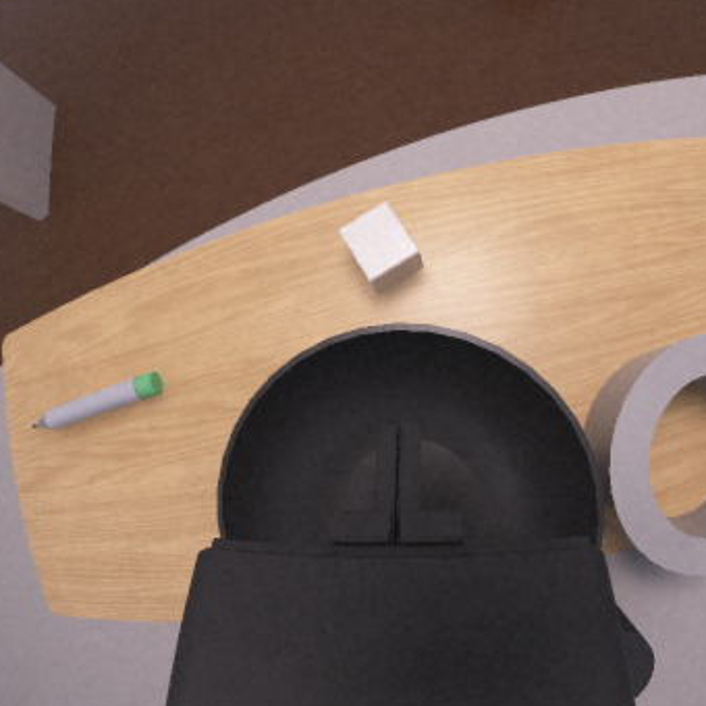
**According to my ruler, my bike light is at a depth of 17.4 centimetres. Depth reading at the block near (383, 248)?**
around 21.6 centimetres

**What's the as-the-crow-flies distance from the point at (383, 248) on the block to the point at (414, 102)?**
around 108.3 centimetres

